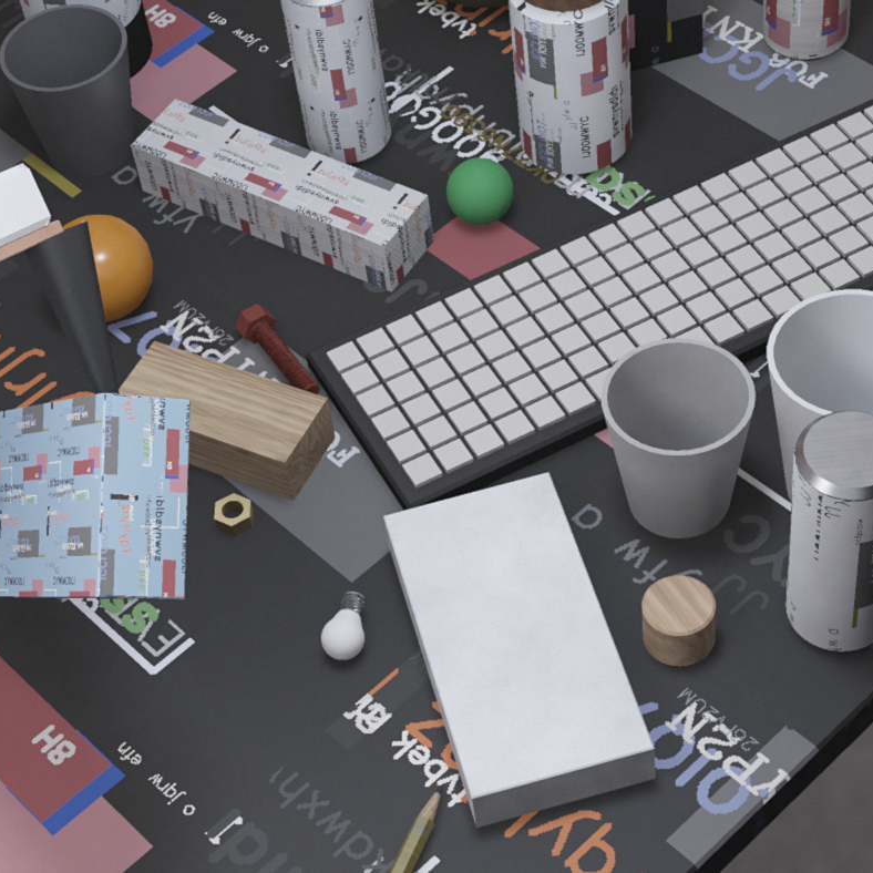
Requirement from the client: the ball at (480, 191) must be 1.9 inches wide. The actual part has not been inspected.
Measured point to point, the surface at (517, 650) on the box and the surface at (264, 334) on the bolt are 10.8 inches apart.
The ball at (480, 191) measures 1.5 inches across.
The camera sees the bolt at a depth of 50 inches.
